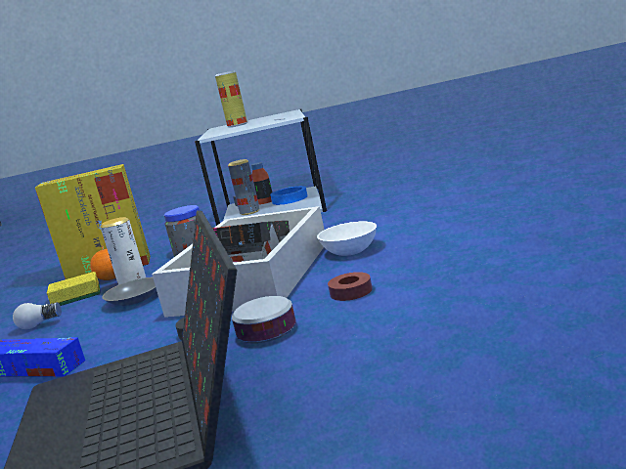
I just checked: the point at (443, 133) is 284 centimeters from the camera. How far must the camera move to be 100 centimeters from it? Going by the figure you gave, it's 184 centimeters.
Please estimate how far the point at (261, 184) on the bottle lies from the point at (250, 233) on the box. Straight line: 86.7 centimeters.
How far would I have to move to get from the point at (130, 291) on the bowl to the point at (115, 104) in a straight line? 454.2 centimeters
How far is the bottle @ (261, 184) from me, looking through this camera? 207.8 centimeters.
